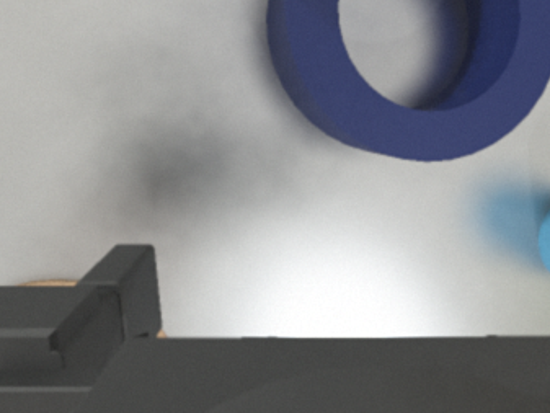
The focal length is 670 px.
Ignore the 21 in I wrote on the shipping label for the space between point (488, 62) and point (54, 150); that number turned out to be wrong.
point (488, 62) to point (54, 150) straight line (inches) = 7
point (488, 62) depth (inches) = 11
